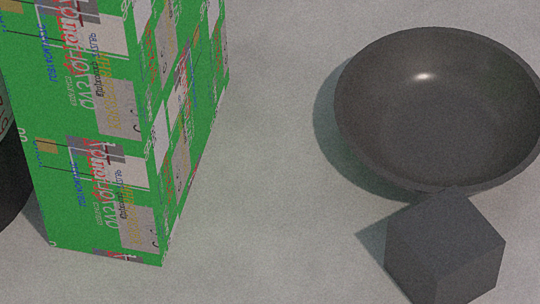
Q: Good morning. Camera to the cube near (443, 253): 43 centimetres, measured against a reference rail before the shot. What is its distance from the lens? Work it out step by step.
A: Distance from the camera = 43.0 cm (from the question)
No estimate is needed, so the answer is 43.0 cm.
